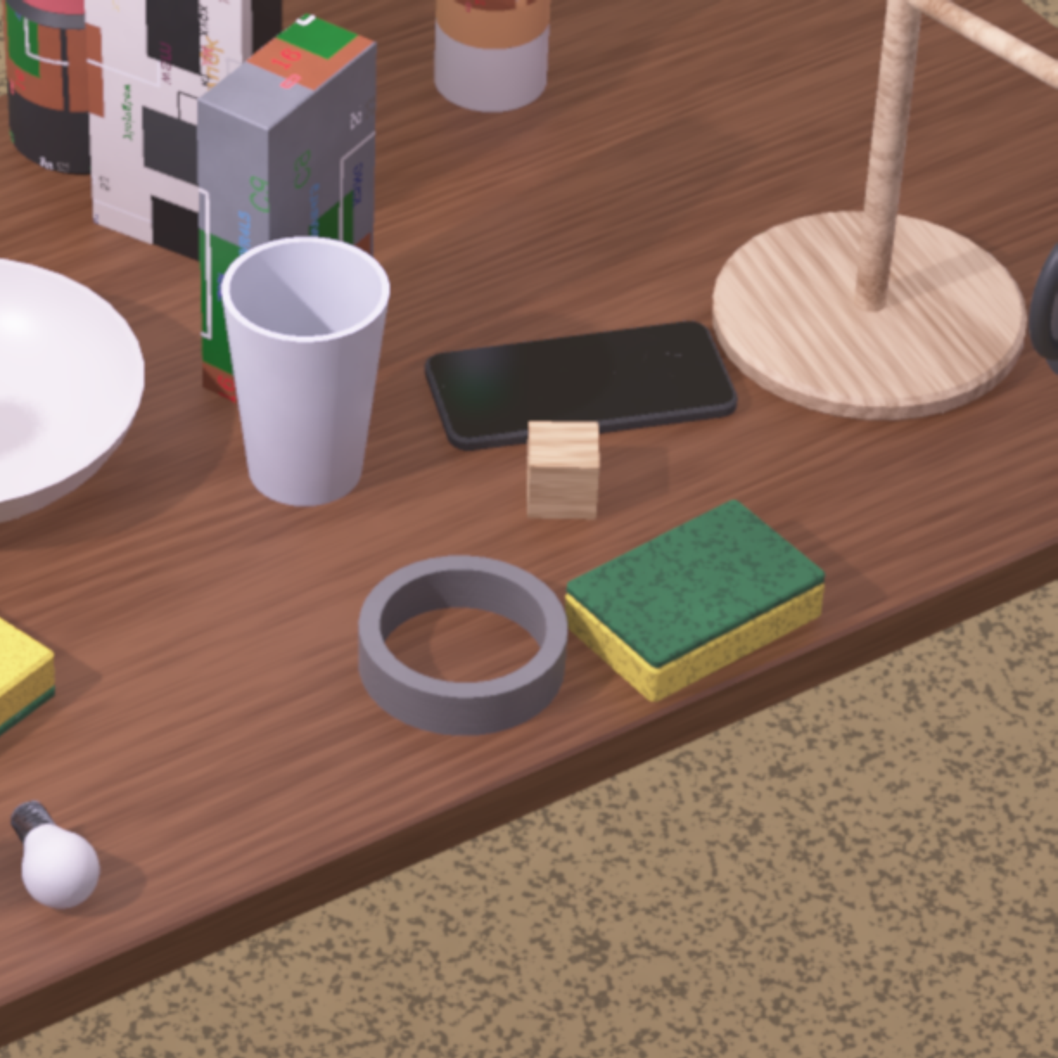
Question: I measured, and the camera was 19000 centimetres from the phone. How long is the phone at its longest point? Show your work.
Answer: 19000 centimetres can't be right, so I'll go by the picture.
Depth: about 206.4 cm
Endpoints: (436, 404), (722, 366)
Size in the image = sqrt((722 - 436)^2 + (404 - 366)^2) = 289 px
Focal length: about 4220 px
Actual size = depth * size in the image / focal length = 206.4 * 289 / 4220 = 14.1 cm
